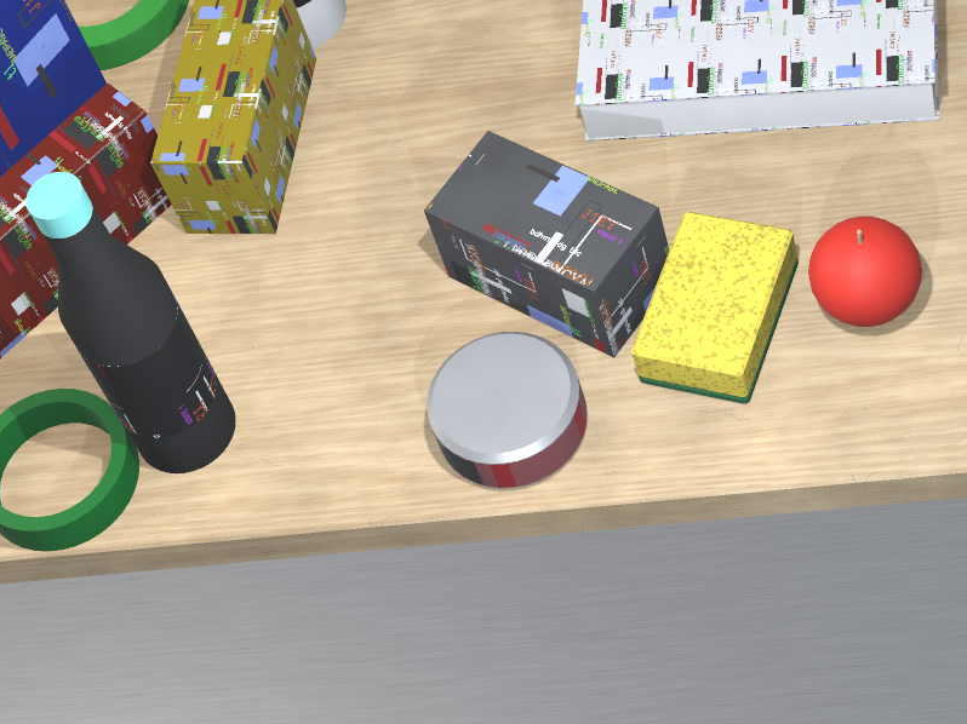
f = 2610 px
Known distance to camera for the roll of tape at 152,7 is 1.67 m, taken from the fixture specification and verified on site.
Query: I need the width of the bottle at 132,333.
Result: 0.06 m.
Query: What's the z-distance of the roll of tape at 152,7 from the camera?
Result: 1.67 m.
